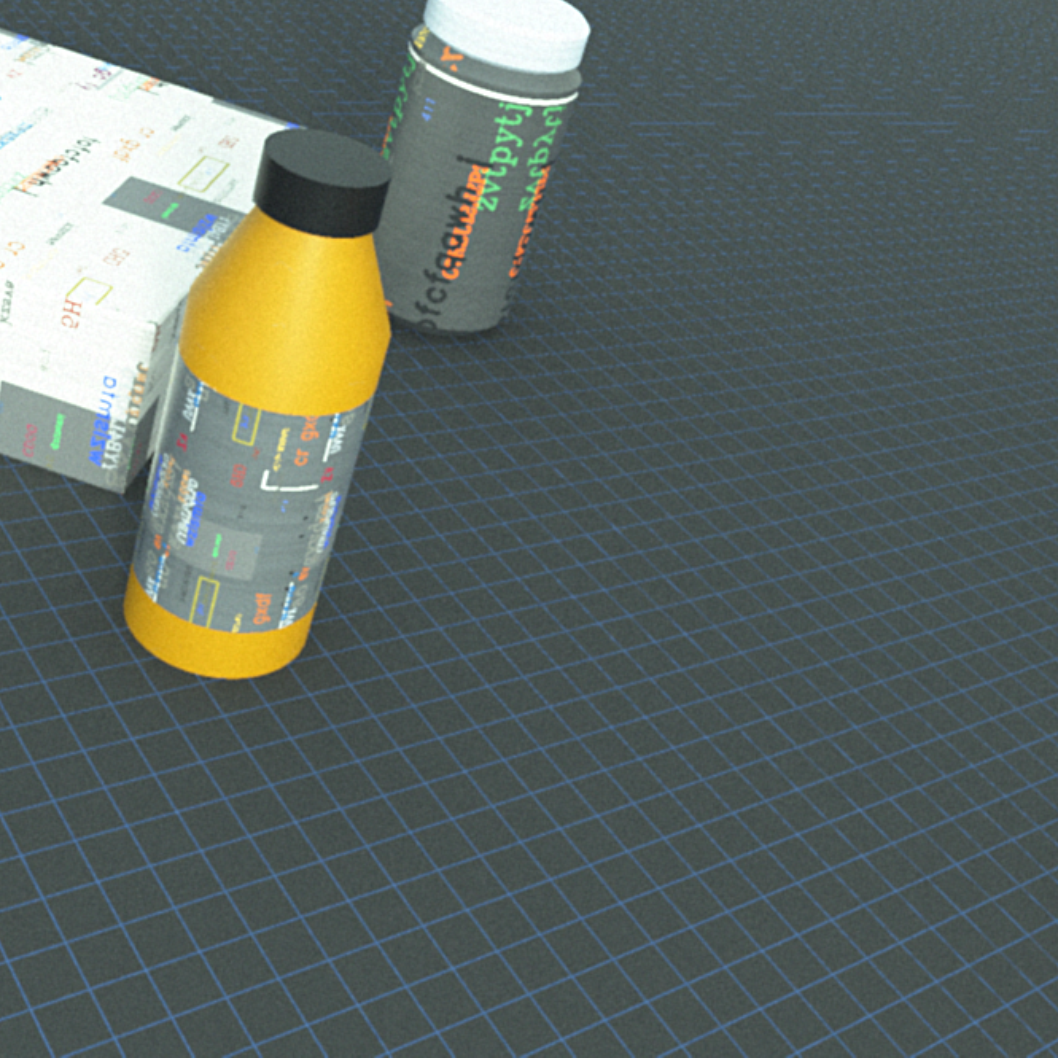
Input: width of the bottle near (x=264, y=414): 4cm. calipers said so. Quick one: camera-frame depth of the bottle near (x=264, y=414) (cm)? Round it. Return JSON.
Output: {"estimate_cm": 33}
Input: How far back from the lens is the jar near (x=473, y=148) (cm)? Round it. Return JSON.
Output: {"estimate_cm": 48}
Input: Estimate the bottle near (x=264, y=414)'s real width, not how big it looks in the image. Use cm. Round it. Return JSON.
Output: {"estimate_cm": 4}
